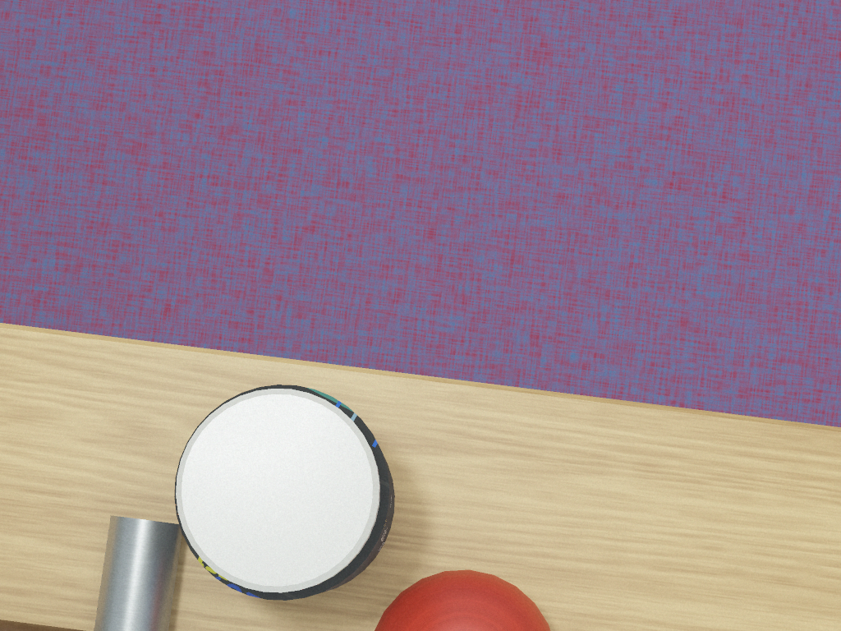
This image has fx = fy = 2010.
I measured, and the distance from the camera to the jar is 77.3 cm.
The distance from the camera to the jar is 77.3 cm.
